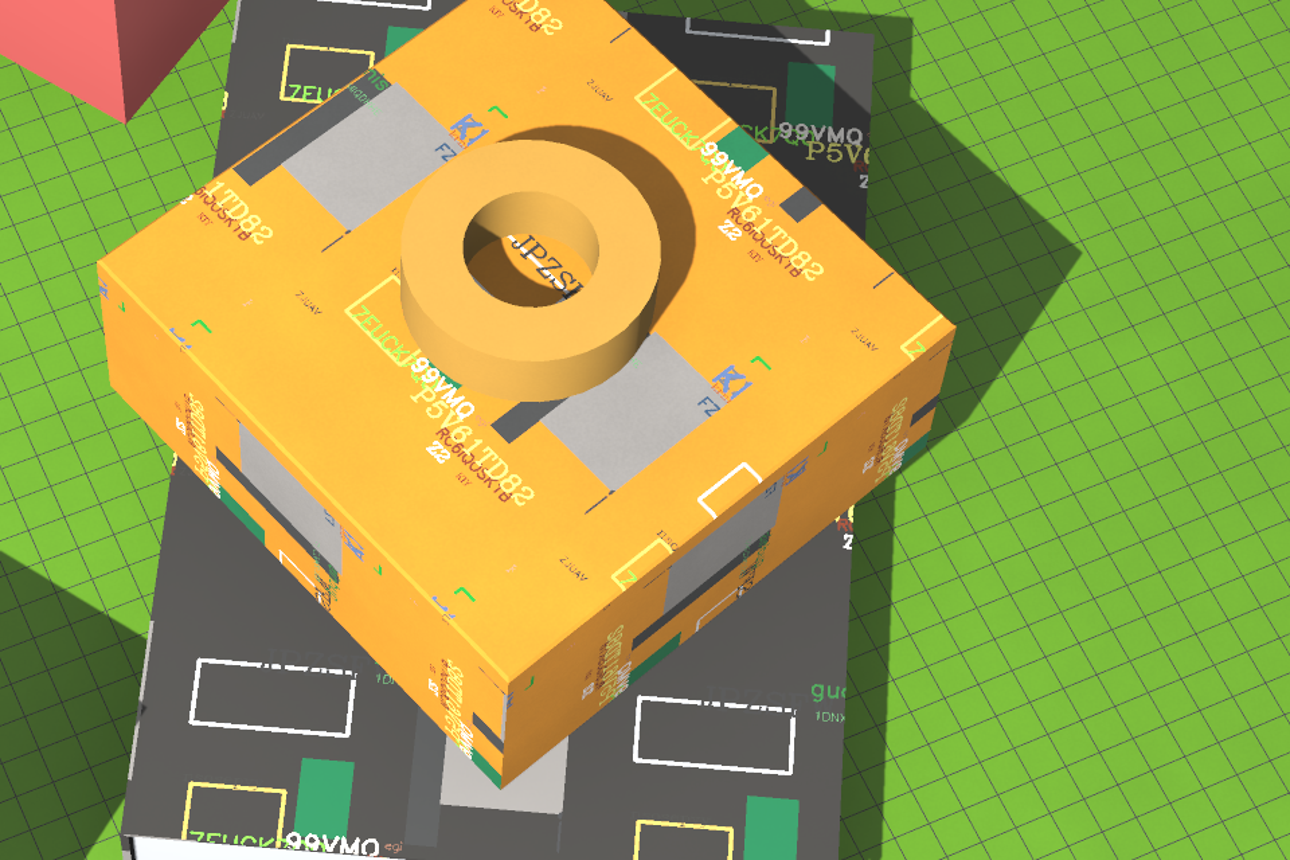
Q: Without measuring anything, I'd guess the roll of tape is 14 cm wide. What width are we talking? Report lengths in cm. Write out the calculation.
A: Depth ~ 91.7 cm
Endpoints: (401, 270), (659, 270)
Size in the image = 659 - 401 = 258 px
Focal length ~ 3940 px
True size = depth * size in the image / focal length = 91.7 * 258 / 3940 = 6.0 cm
